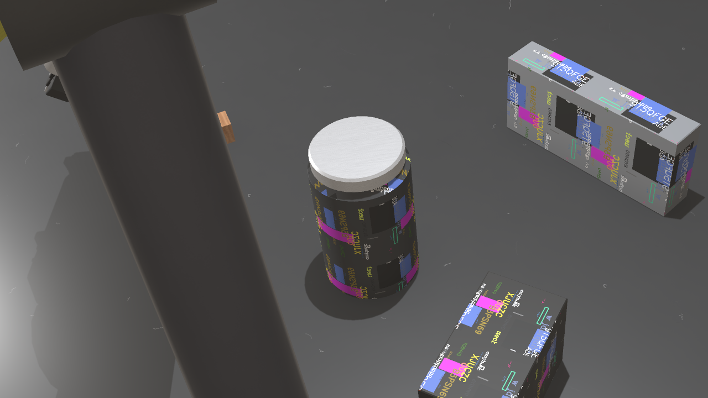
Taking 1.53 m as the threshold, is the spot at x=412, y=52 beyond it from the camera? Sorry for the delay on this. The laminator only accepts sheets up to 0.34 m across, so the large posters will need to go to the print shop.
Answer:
no
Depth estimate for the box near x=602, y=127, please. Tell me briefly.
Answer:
The distance from the camera to the box near x=602, y=127 is 0.864 m.
